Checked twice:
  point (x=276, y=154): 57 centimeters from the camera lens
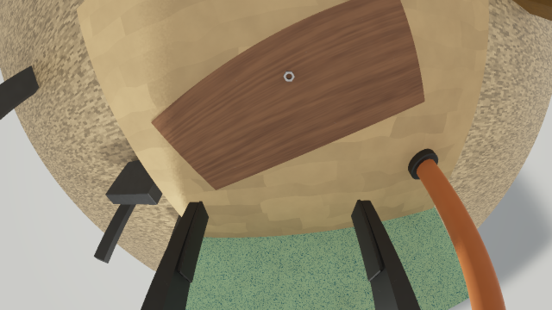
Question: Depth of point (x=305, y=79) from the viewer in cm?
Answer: 43.2 centimeters.

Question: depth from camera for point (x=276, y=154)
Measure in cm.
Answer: 57 centimeters.

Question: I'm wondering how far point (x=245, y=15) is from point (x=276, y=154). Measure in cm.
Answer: 38 centimeters.

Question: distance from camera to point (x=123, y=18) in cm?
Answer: 31.1 centimeters.

